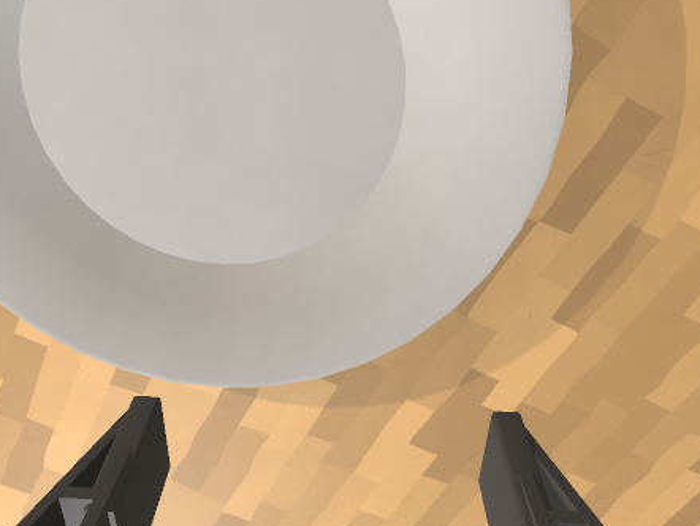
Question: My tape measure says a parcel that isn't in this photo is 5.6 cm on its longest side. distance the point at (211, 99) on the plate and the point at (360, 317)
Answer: 10.5 cm

